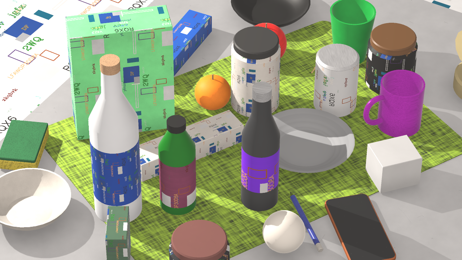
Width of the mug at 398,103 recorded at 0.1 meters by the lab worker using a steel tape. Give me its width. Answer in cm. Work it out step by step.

True size ≈ 10.0 cm, as given
There's nothing to calculate: the width is 10.0 cm.
